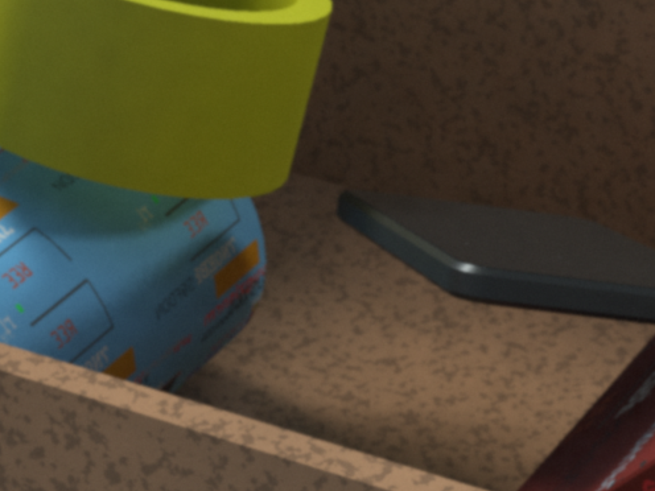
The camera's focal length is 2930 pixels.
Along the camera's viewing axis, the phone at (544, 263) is 67 cm out.
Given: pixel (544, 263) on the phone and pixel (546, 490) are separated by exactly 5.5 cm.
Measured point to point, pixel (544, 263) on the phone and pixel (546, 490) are 5.5 cm apart.
